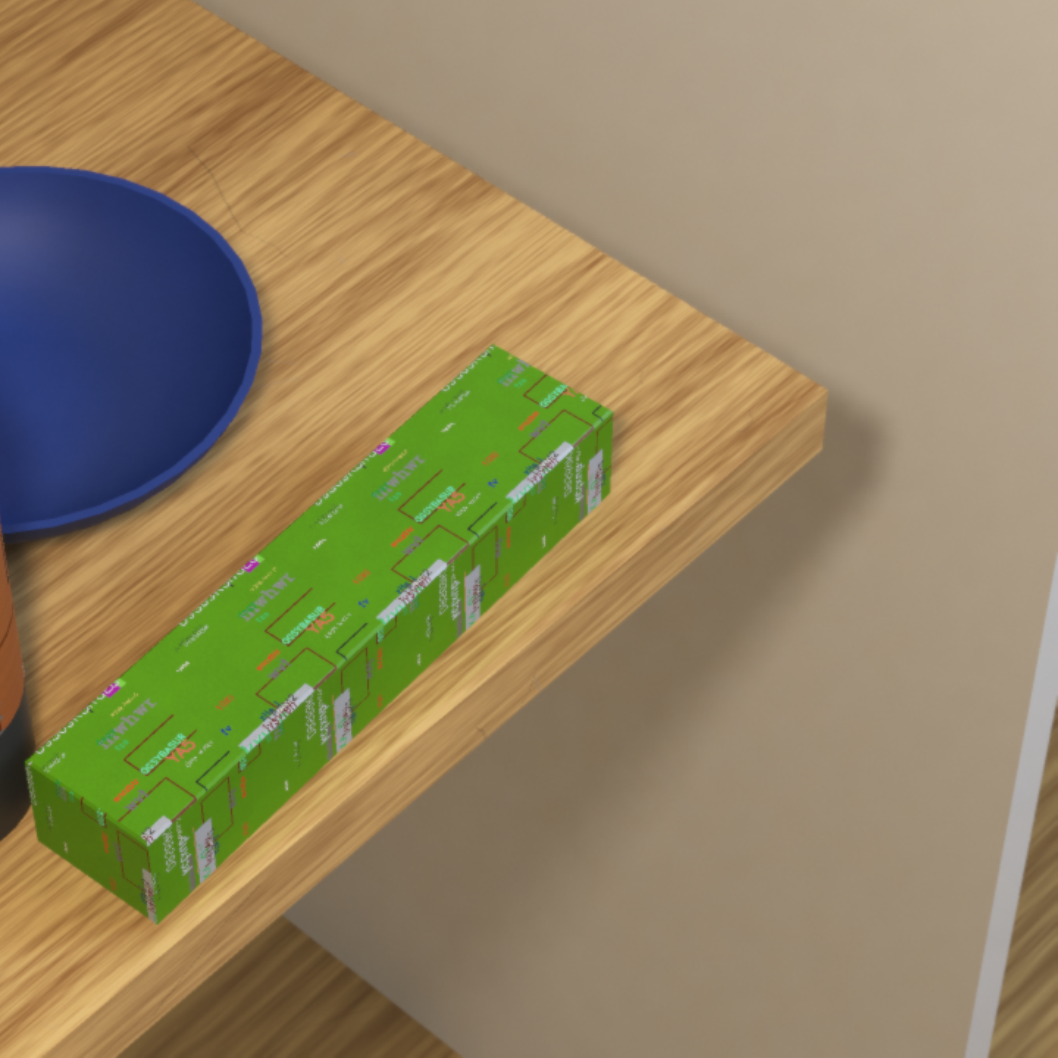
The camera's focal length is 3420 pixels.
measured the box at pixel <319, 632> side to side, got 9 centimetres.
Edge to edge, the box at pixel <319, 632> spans 9 centimetres.
